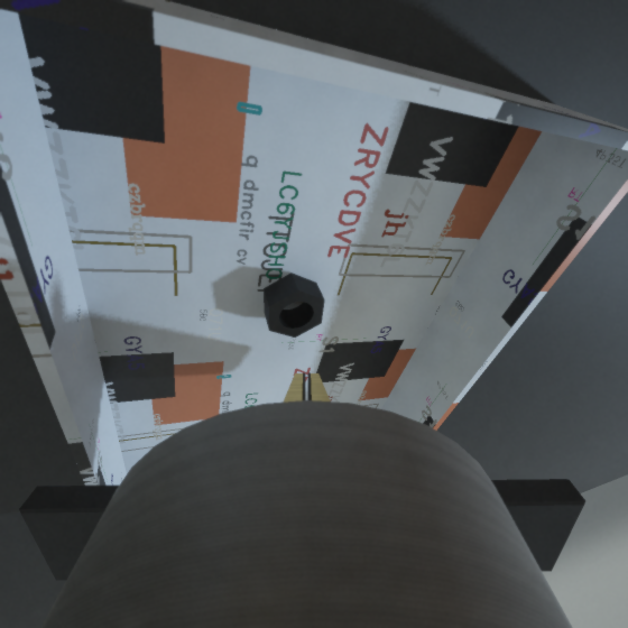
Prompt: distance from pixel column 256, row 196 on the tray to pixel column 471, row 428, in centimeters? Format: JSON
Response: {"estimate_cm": 21.6}

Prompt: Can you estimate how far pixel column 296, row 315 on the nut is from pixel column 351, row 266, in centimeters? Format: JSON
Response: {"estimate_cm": 2.2}

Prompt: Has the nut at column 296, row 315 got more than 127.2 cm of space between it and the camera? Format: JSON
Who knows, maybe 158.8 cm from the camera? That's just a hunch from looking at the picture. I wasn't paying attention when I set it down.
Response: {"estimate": false}

